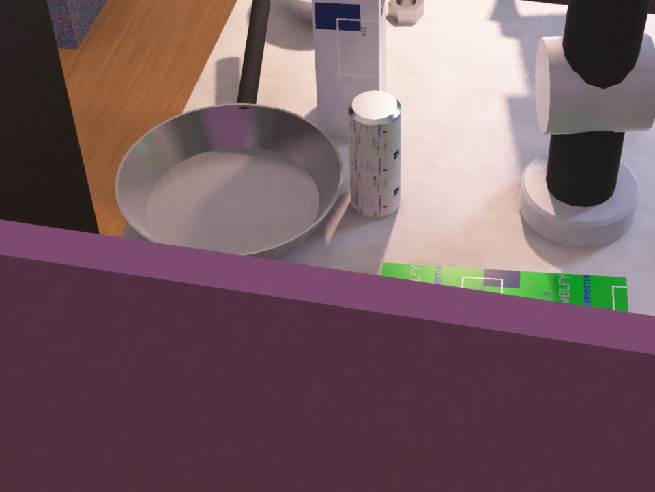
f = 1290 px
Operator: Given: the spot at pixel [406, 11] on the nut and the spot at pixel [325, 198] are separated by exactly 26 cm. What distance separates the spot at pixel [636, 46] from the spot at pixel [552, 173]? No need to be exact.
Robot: ~14 cm.
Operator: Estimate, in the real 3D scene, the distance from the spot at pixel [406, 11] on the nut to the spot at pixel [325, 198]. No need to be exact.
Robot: 26 cm.
